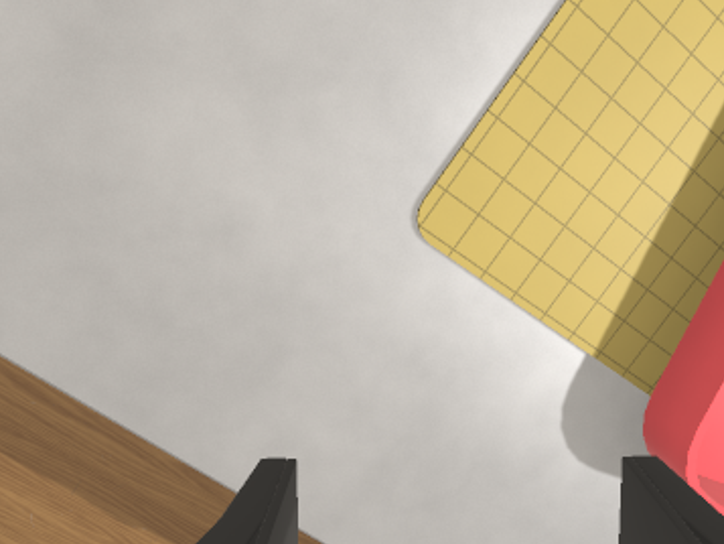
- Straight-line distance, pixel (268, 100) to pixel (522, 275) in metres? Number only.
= 0.125
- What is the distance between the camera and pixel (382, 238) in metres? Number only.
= 0.261
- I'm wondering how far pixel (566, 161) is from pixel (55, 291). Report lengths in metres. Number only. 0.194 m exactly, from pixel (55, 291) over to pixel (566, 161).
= 0.194
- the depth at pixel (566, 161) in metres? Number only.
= 0.25
